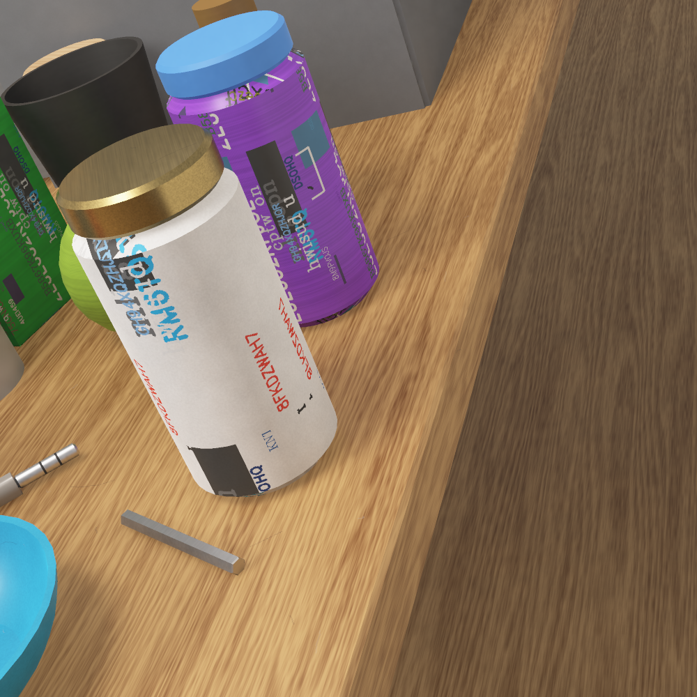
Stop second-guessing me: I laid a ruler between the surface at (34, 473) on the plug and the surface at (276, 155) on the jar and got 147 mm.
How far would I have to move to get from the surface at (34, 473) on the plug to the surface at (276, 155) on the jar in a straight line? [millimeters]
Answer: 147
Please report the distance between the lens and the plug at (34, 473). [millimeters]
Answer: 404
